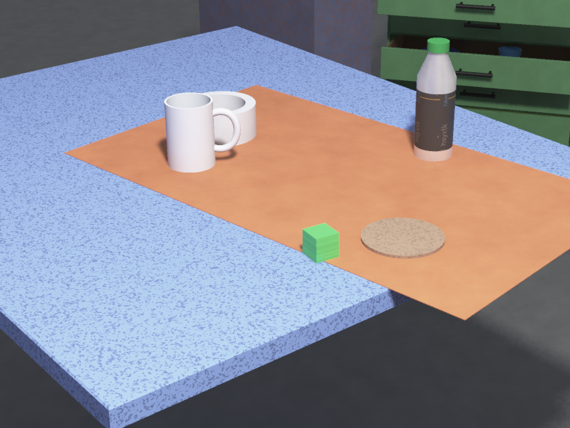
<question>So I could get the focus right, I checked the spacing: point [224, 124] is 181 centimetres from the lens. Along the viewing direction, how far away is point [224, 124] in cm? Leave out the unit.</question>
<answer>181</answer>
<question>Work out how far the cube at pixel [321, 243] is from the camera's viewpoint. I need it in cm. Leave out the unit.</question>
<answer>145</answer>
